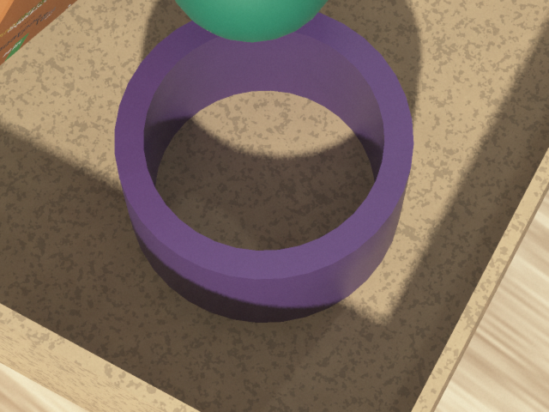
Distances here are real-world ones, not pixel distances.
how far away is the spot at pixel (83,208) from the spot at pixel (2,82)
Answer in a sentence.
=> It's about 5.7 cm.
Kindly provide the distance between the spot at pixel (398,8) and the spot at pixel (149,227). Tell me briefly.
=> Approximately 13.9 cm.
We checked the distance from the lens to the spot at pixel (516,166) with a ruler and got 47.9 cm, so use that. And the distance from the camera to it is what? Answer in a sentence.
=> I'll go with the given 47.9 cm.
